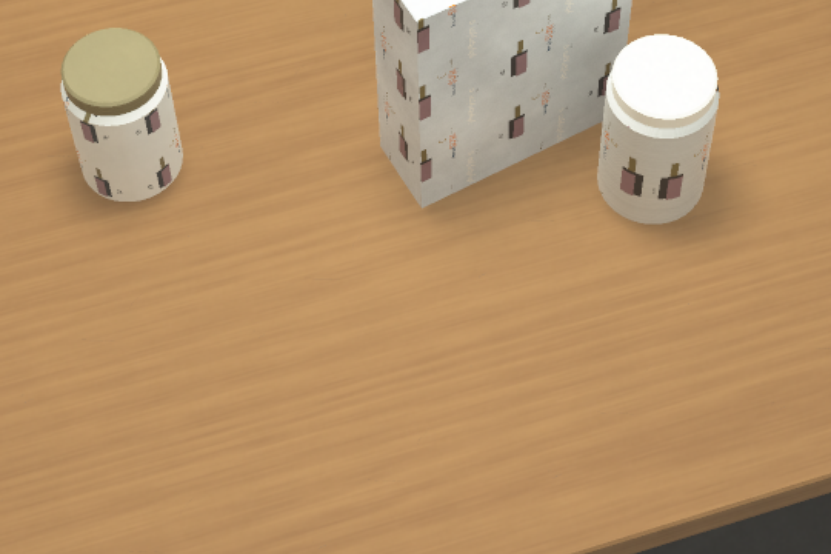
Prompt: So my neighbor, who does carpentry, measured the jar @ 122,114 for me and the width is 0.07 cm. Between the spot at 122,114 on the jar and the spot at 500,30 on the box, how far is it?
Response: 0.26 m

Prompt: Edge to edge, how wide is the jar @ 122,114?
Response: That 0.07 cm doesn't fit this picture. I'd estimate 0.07 m.

